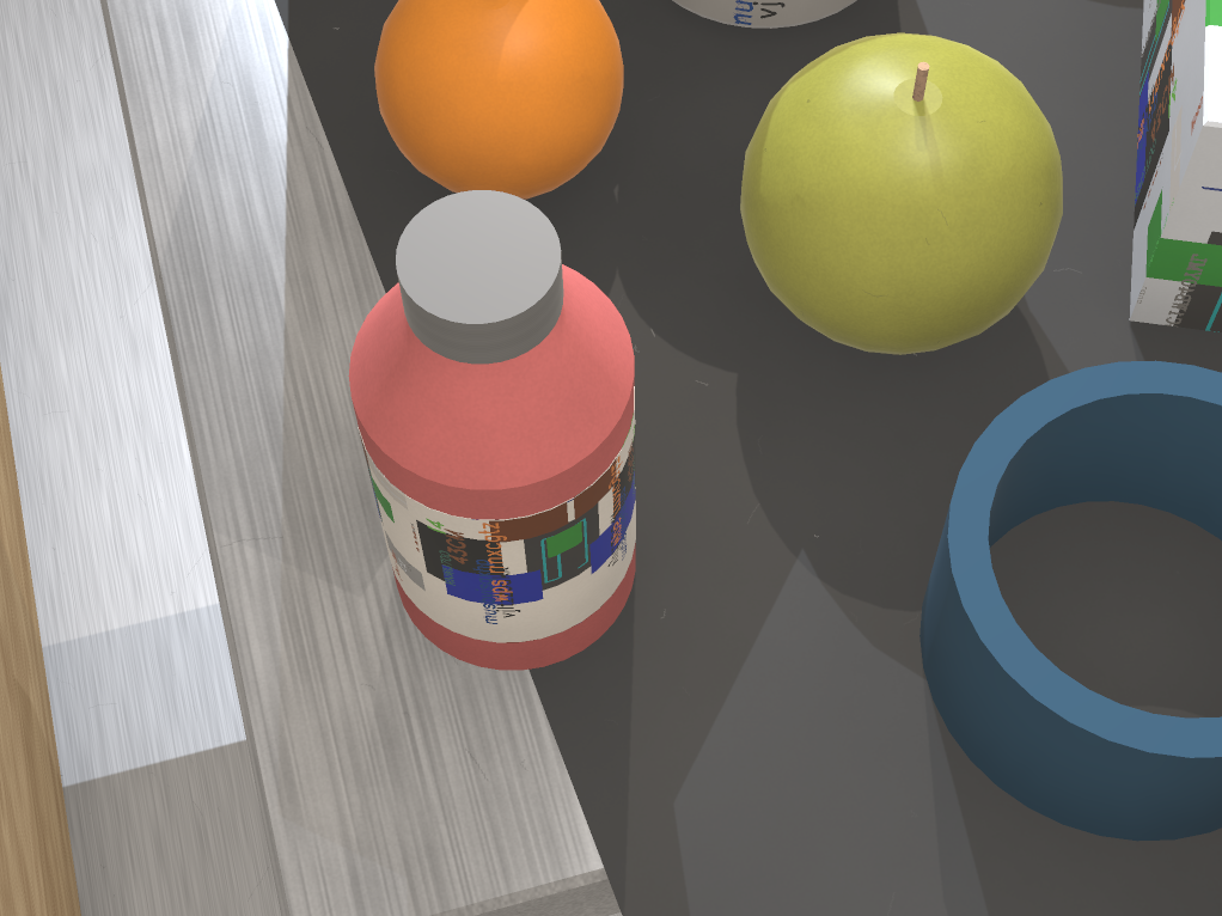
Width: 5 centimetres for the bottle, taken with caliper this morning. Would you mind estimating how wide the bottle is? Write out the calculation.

Actual size = 5.0 cm (given)
Answer: 5.0 cm
